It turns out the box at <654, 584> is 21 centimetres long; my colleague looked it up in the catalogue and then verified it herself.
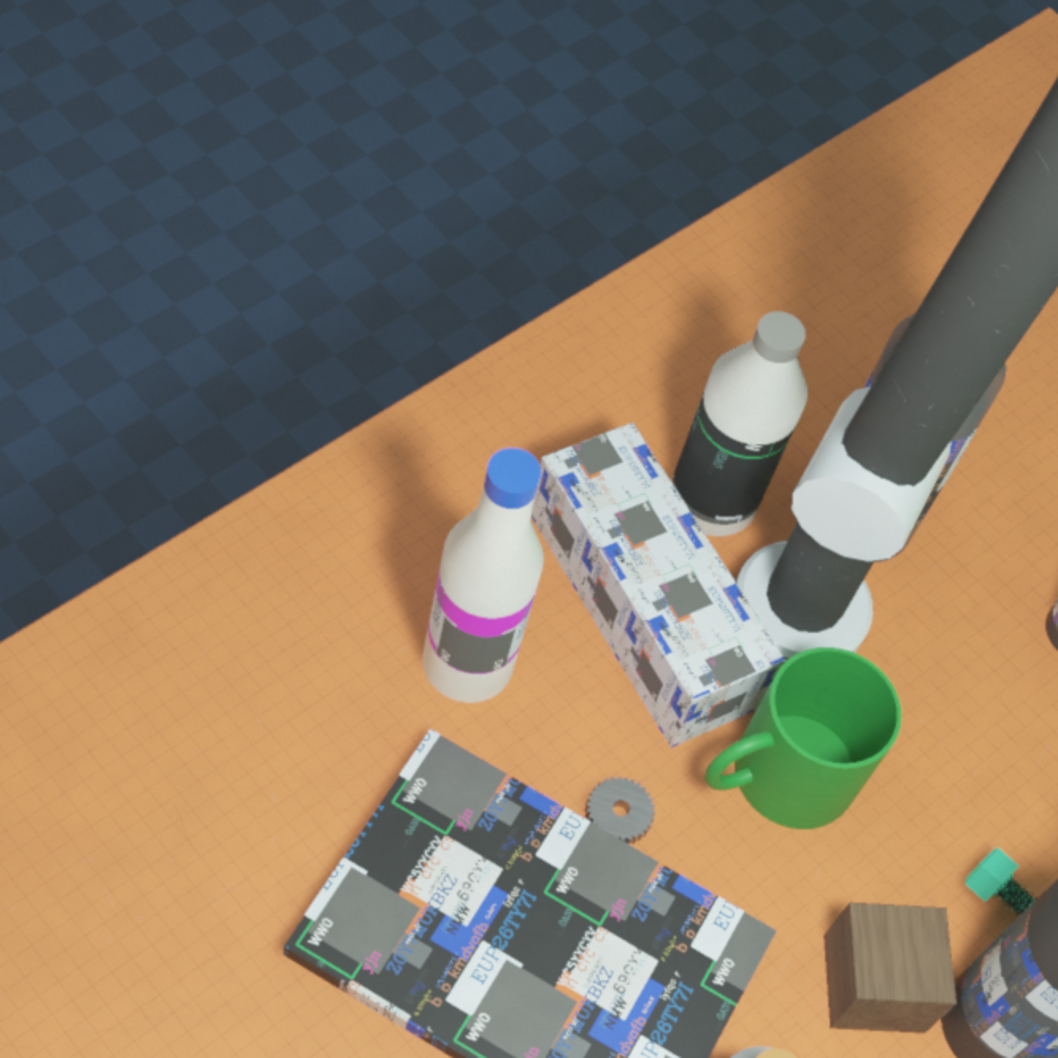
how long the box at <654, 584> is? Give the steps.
Physical size = 21.0 cm (your figure)
So the length is 21.0 cm.
